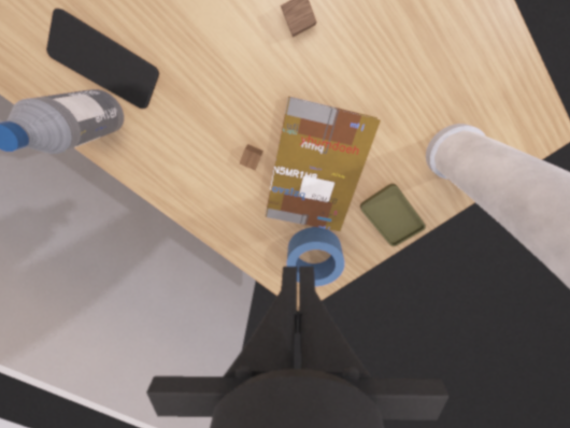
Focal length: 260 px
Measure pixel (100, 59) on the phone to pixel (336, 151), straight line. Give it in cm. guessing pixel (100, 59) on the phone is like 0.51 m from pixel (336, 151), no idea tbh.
36.6 cm
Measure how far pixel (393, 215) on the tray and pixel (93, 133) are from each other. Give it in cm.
49.7 cm
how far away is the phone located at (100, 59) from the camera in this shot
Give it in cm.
37.5 cm
